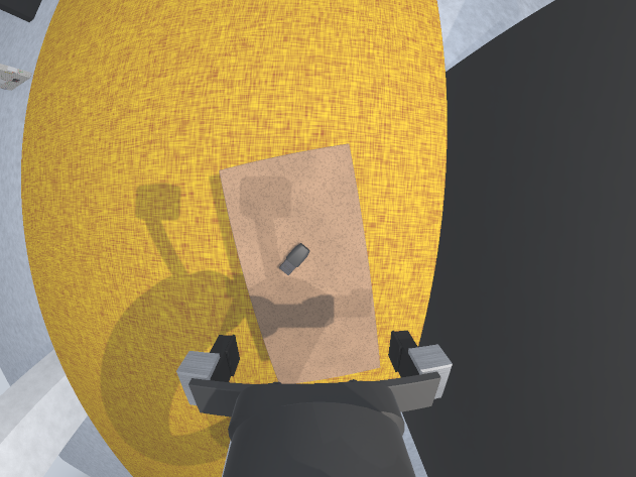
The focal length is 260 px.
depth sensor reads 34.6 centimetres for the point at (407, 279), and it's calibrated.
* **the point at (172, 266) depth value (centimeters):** 32.6
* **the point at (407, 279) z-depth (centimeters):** 34.6
